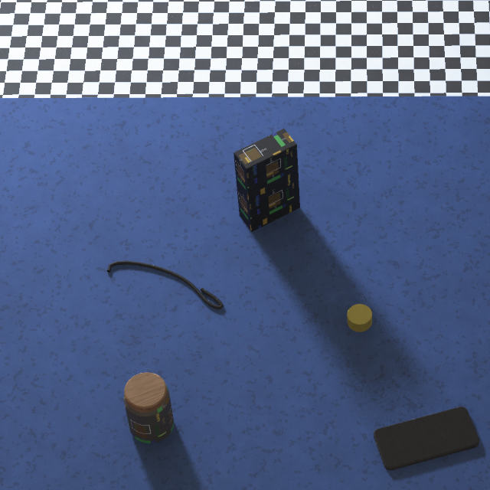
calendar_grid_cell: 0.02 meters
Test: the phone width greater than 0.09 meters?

no

